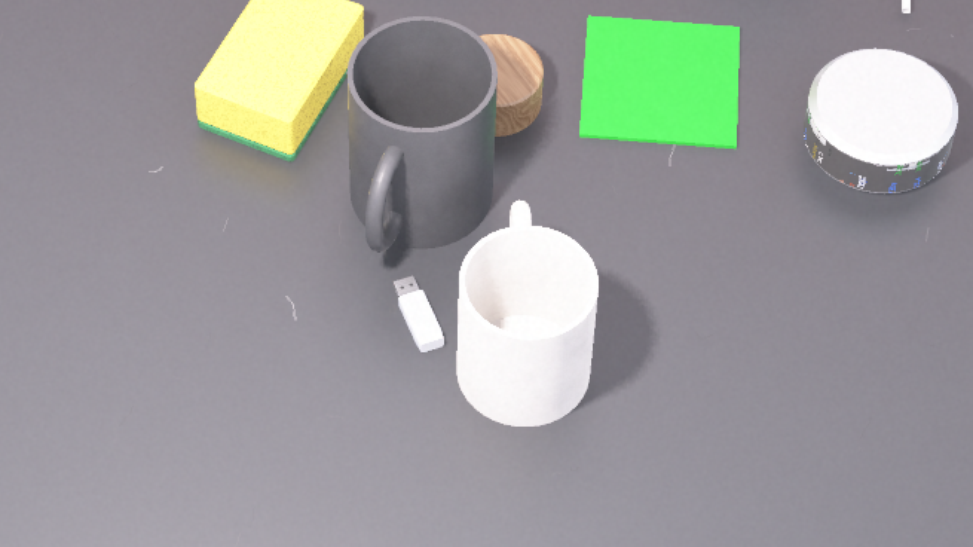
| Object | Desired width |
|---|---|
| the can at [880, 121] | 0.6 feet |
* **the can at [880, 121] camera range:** 5.1 feet.
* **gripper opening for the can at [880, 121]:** 0.3 feet.
